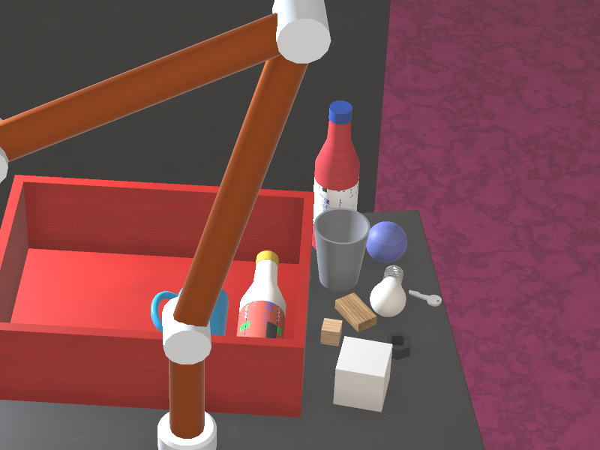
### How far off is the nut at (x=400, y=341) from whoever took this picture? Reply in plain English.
Depth: 2.41 metres.

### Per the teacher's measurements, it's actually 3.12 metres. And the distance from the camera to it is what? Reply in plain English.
According to the information above, 3.12 metres.

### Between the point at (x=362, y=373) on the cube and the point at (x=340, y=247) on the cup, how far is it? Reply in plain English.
Straight line: 0.27 metres.

